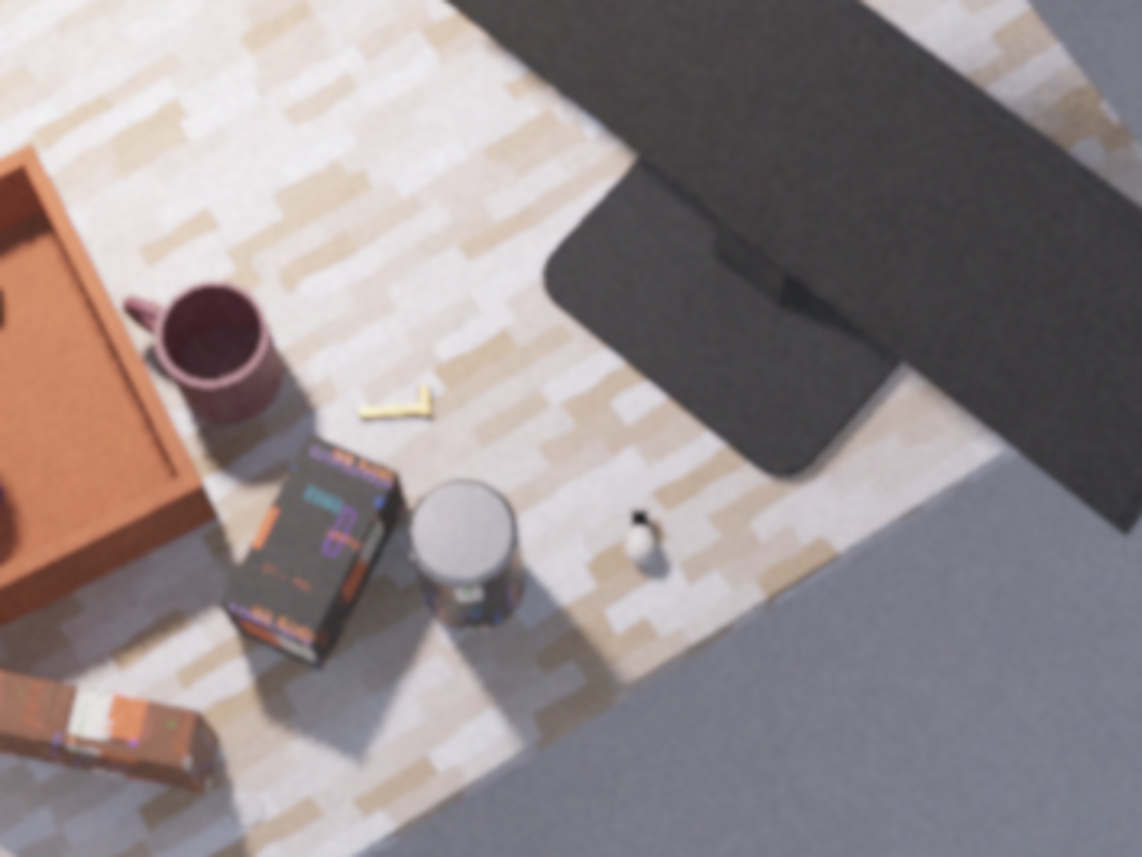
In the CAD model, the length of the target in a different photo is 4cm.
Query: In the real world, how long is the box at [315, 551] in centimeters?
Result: 13cm
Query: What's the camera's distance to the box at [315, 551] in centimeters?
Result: 158cm
